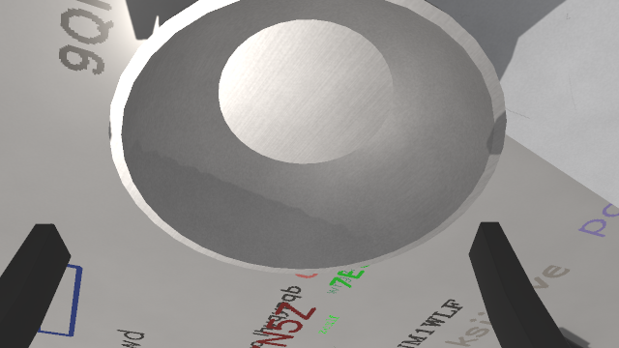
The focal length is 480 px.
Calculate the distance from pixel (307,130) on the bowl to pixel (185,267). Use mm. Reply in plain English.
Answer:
From pixel (307,130) on the bowl to pixel (185,267) it is 103 mm.
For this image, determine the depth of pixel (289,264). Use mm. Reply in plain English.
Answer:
Pixel (289,264) has a depth from the camera of 167 mm.
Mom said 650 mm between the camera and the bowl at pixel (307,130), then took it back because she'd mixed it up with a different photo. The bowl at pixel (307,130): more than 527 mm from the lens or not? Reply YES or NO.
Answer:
NO
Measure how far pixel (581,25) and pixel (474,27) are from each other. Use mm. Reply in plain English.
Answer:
The vector from pixel (581,25) to pixel (474,27) has a length of 32 mm.
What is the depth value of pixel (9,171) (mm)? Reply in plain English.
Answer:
The camera sees pixel (9,171) at a depth of 178 mm.
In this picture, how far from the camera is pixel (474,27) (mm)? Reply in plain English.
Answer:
Along the camera's viewing axis, pixel (474,27) is 142 mm out.
